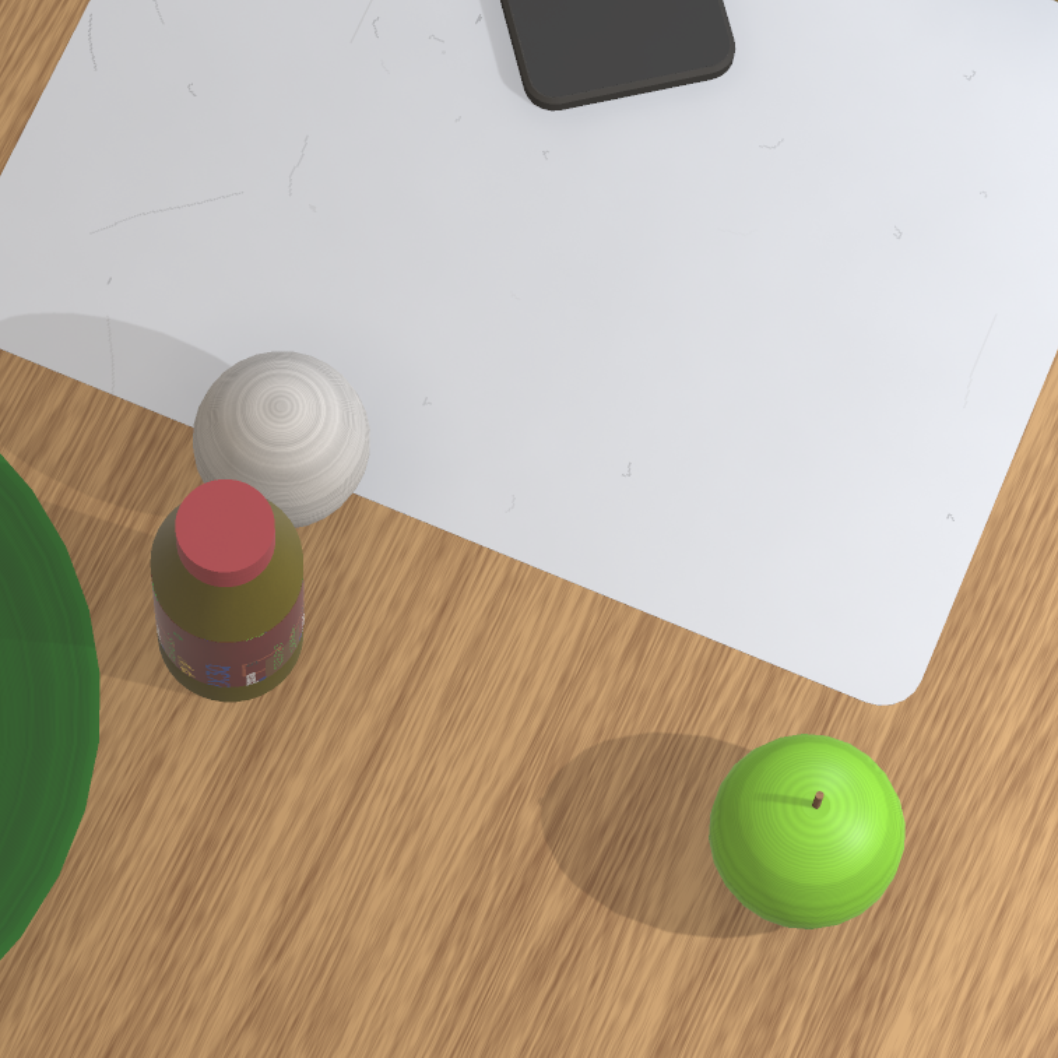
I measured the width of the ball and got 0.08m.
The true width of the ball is 0.08m.
